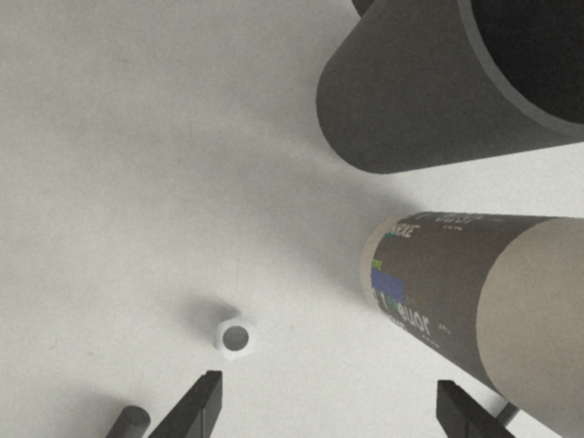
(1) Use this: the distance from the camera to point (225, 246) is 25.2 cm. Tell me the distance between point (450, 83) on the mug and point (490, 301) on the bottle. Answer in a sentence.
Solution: I get 8.1 cm.
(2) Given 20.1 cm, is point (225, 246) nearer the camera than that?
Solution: no
